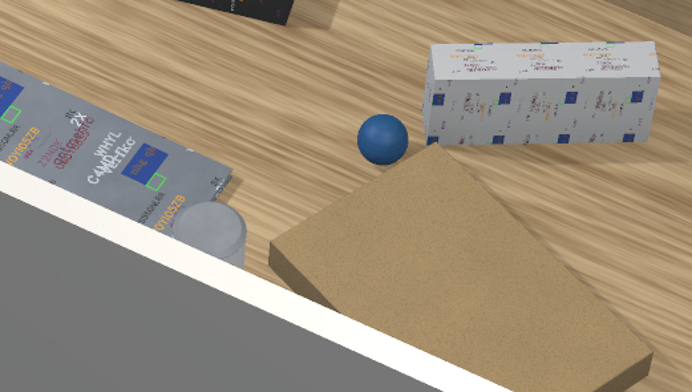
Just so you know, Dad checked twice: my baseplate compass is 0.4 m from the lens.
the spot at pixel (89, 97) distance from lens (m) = 2.9
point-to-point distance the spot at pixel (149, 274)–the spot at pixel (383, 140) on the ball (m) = 0.7
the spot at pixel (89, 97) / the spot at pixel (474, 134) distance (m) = 0.3
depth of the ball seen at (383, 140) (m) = 2.8
